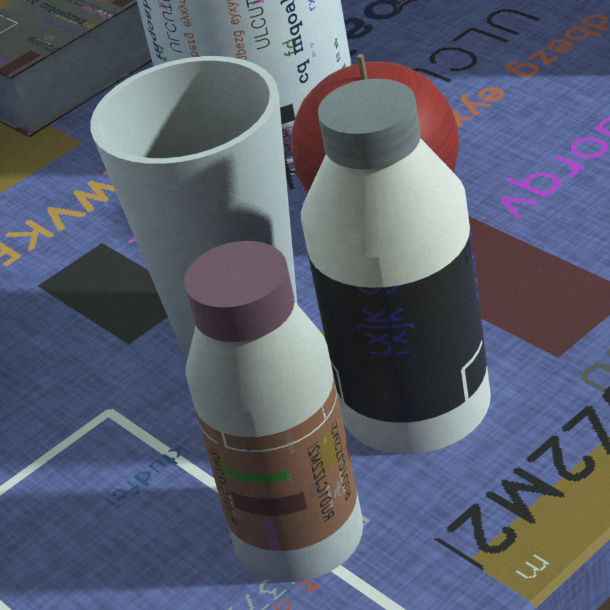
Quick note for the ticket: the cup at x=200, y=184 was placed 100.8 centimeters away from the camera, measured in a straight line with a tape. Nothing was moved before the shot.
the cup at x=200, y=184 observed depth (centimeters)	100.8
